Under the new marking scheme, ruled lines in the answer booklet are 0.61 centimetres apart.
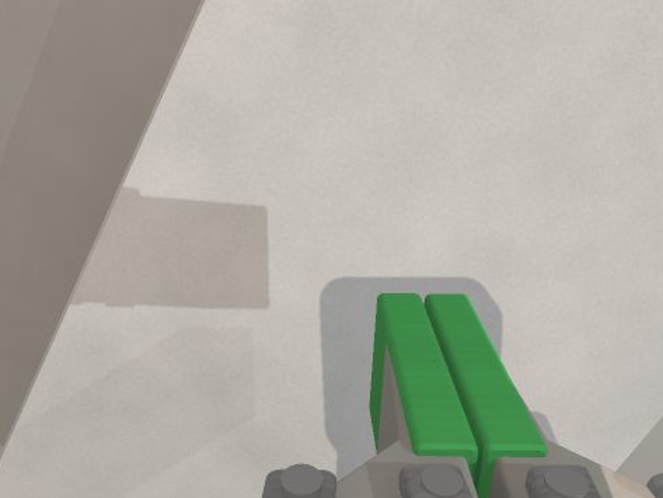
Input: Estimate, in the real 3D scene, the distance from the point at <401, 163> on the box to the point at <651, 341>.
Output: 8 centimetres
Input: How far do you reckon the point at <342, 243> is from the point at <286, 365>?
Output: 3.6 centimetres
